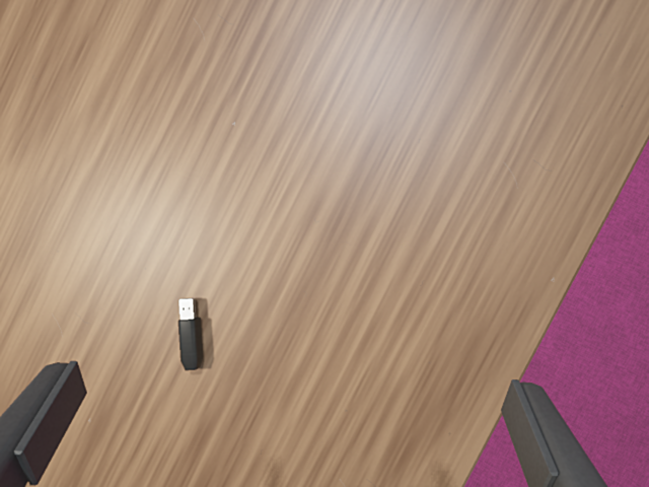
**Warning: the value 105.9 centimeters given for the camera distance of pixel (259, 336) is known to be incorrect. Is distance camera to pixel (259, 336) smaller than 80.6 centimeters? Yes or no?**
yes

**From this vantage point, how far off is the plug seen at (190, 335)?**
about 28.6 centimeters

